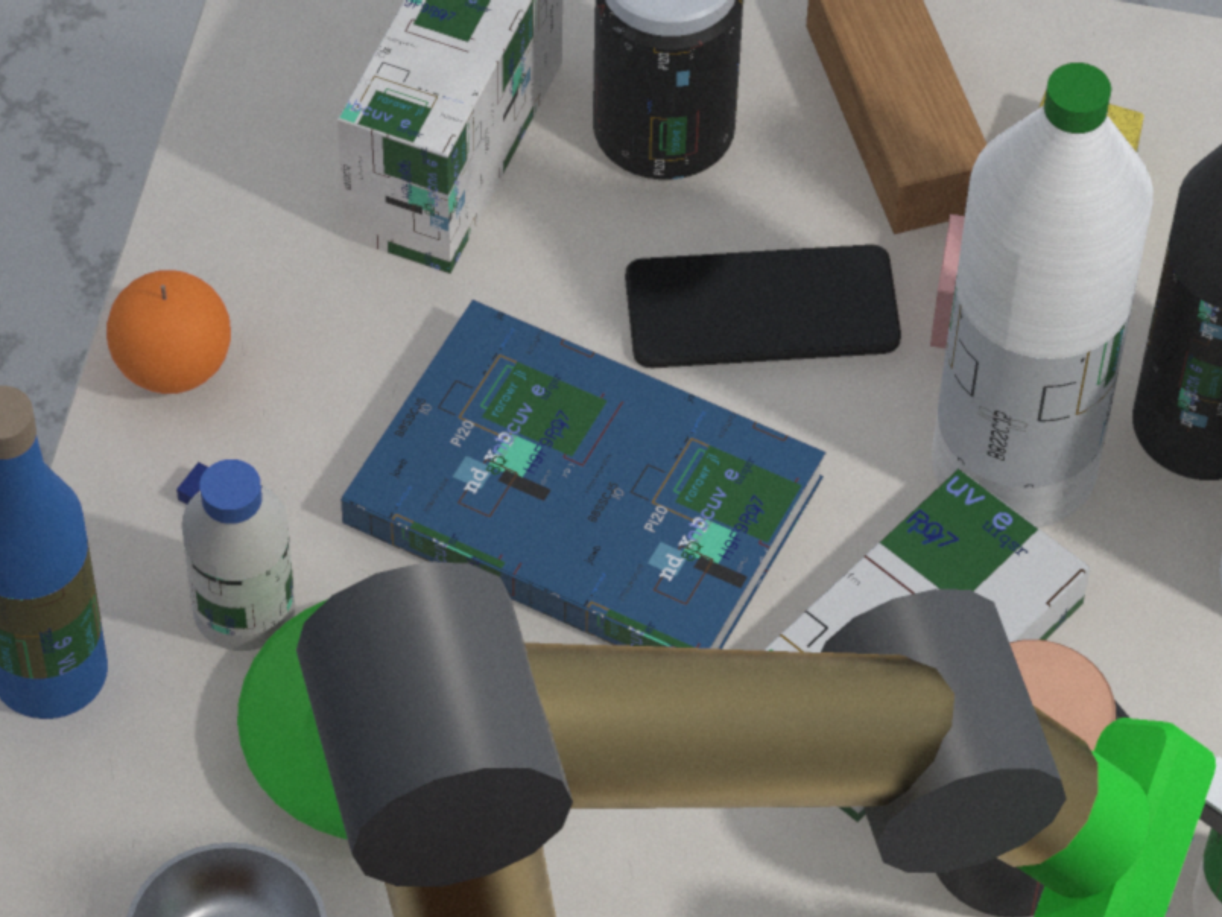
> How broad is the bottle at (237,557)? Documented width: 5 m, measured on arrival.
About 5 cm, going by the photo. Is 5 m a typo?
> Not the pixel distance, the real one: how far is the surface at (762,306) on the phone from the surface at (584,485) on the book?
around 16 cm
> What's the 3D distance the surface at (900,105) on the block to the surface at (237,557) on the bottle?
around 47 cm
